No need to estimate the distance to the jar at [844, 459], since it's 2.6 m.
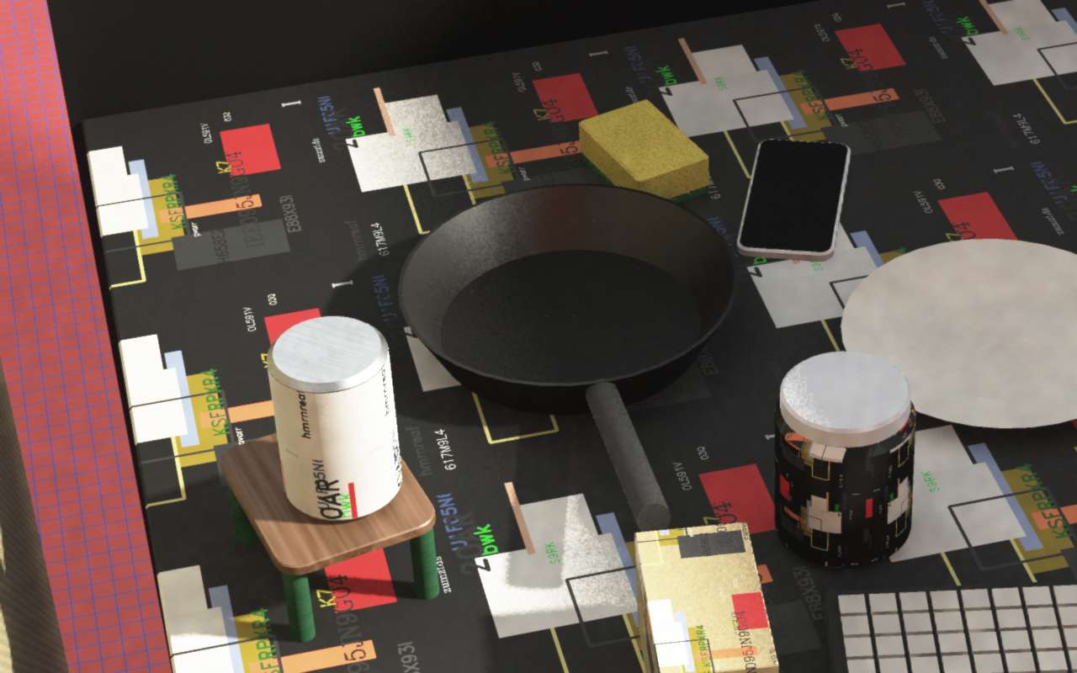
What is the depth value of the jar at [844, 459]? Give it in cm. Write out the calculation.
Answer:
Depth = 260.0 cm (your figure)
So the depth is 260.0 cm.
